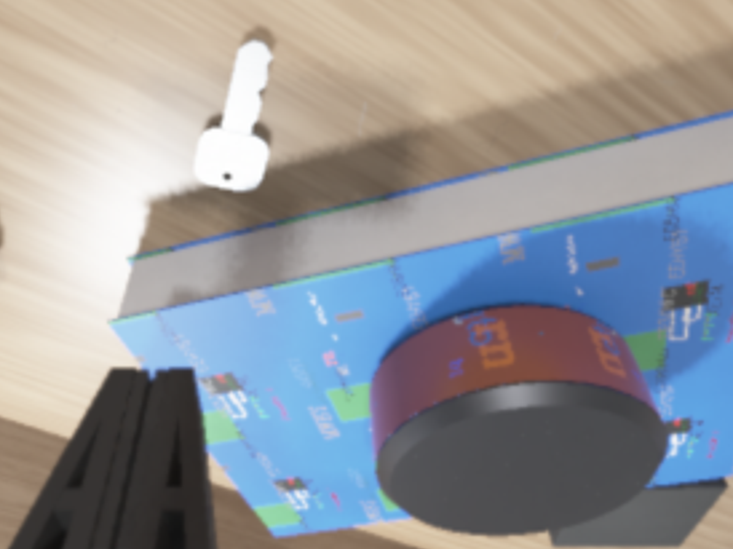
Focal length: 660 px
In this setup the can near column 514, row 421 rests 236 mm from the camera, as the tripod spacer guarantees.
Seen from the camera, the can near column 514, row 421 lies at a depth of 236 mm.
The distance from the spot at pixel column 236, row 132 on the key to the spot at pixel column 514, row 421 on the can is 140 mm.
